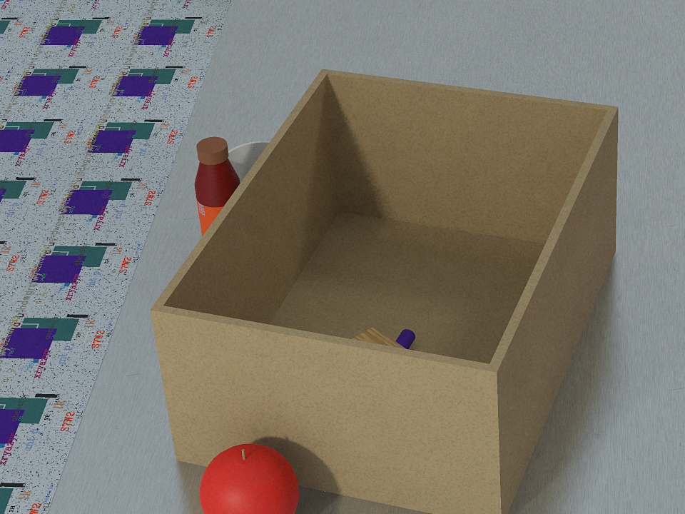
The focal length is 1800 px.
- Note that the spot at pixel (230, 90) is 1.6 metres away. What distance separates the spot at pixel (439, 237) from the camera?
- ~1.39 metres
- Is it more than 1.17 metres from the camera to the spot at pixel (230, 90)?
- Yes
